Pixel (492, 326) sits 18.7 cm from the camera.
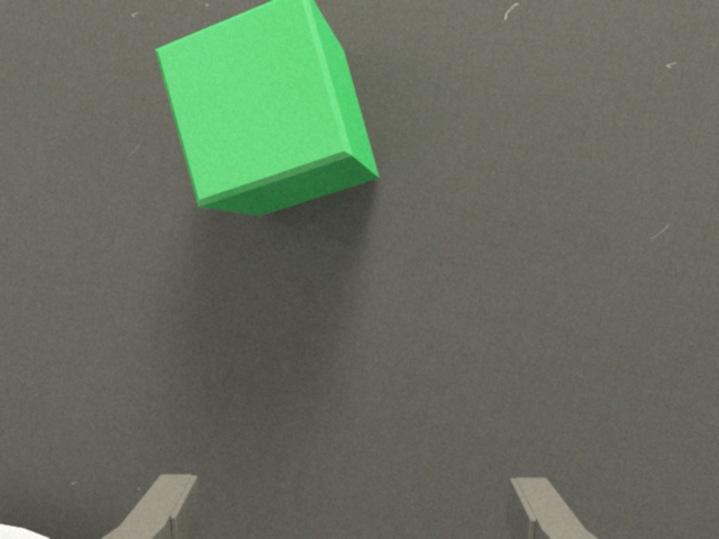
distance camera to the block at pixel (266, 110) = 14.7 cm
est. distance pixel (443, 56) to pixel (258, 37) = 7.3 cm
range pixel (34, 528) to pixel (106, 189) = 16.3 cm
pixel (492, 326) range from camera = 18.7 cm
